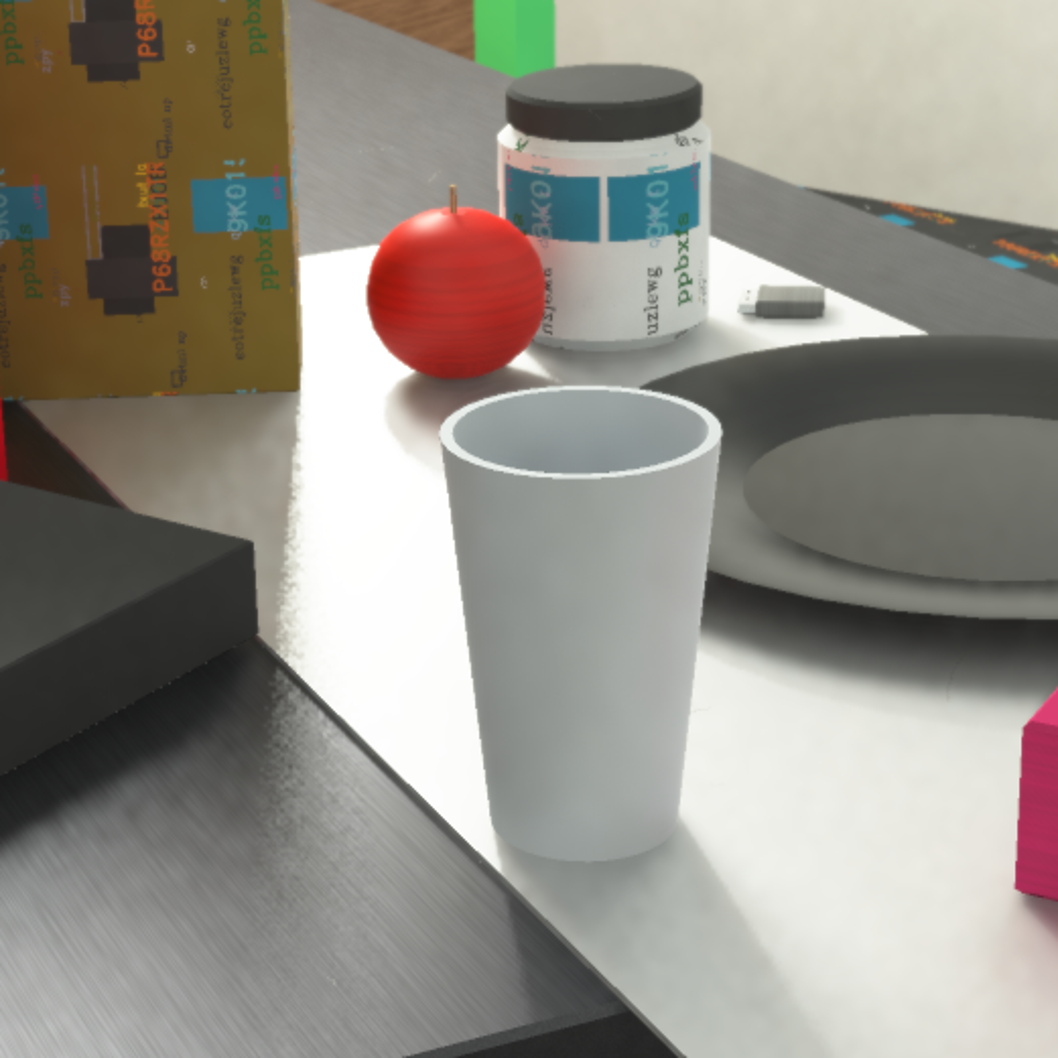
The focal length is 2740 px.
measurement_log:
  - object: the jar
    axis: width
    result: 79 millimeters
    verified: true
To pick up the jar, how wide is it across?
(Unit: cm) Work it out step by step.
Physical span ≈ 7.9 cm (given)
No estimate is needed, so the answer is 7.9 cm.
